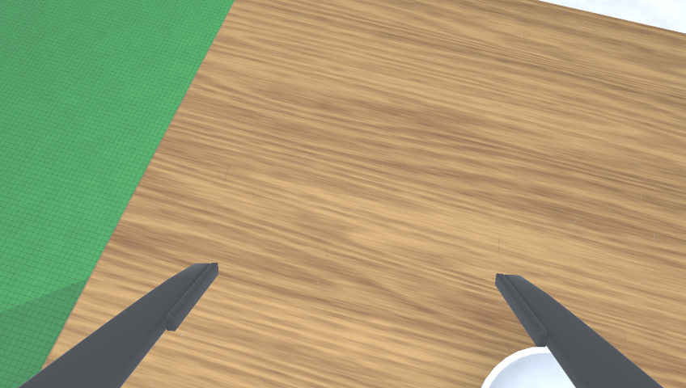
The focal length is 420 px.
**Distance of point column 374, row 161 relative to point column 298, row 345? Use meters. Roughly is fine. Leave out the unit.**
0.12

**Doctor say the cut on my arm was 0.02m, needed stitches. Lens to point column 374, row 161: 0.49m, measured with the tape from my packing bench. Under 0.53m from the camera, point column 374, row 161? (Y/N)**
Y

